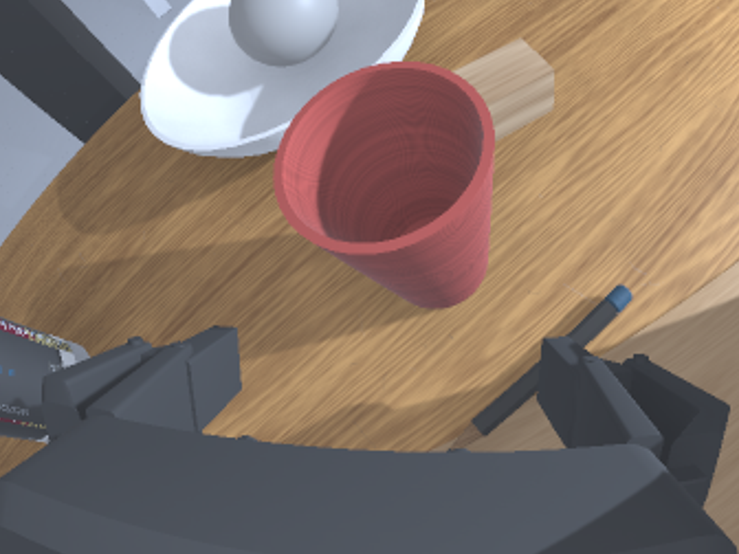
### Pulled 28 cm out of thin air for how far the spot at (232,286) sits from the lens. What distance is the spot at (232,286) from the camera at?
~24.2 cm

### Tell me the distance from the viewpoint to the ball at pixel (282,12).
~22.1 cm

